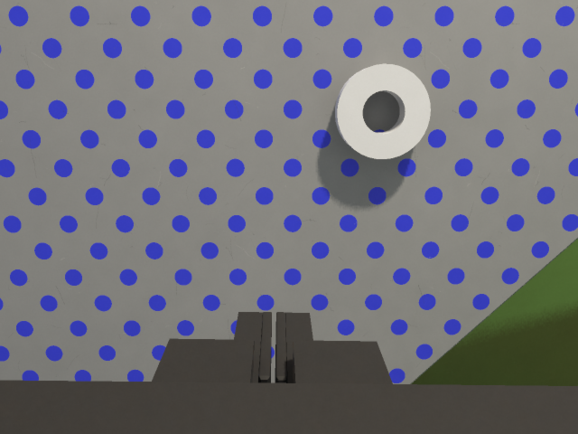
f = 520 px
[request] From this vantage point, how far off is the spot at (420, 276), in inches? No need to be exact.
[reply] approximately 17 inches
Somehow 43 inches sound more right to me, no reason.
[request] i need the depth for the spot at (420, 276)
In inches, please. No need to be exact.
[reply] approximately 17 inches
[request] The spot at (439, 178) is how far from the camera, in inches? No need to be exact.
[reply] approximately 17 inches
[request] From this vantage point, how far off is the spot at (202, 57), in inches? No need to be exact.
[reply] approximately 16 inches
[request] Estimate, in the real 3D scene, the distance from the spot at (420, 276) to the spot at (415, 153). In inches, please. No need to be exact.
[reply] approximately 4 inches
